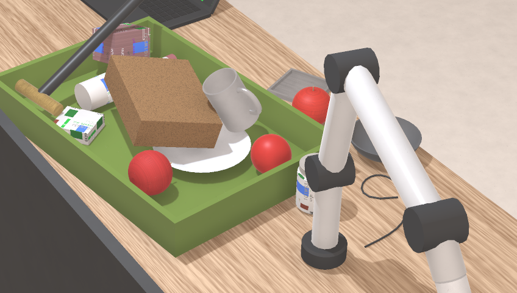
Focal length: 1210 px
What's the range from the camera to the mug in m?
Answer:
Approx. 2.28 m.
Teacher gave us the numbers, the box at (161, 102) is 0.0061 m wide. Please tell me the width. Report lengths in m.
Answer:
Roughly 0.19 m. The 0.0061 m figure must have the wrong number or unit.
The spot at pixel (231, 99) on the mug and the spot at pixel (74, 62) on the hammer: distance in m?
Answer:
Approx. 0.35 m.
